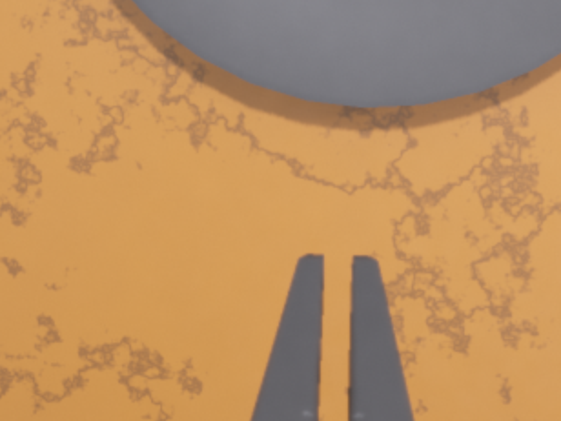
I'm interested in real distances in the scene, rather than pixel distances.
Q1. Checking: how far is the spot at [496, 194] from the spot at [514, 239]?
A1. Around 0.7 in.

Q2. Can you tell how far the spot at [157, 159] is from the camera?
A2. Around 13.6 in.

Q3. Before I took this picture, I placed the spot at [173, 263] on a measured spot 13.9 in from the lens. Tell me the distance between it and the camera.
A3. 13.9 in.

